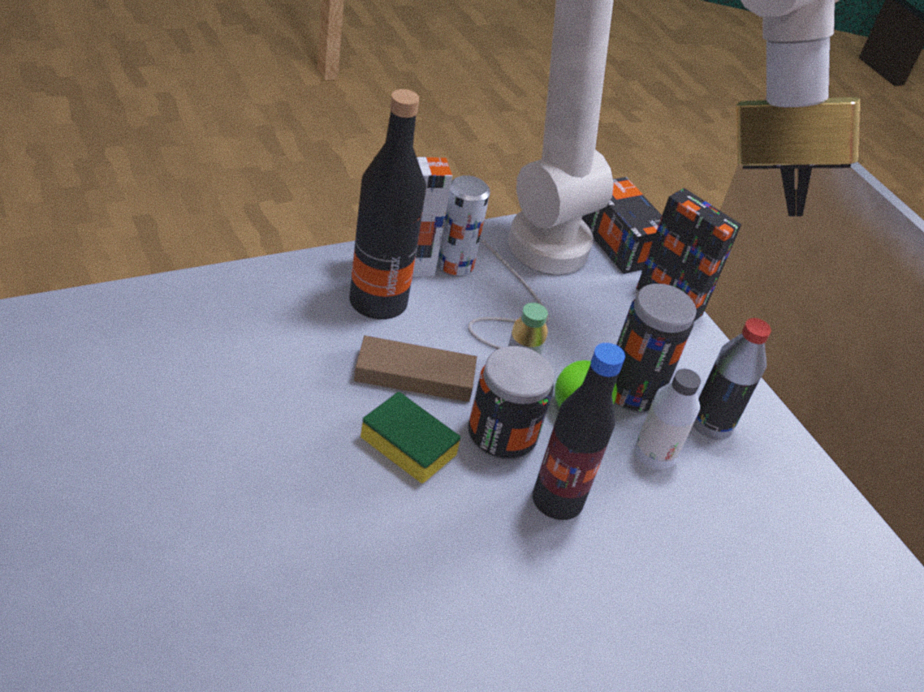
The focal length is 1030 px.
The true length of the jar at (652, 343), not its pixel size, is 16 cm.
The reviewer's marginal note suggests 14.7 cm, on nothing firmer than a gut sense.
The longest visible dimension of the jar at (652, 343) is 16 cm.
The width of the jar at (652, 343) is 7.5 cm.
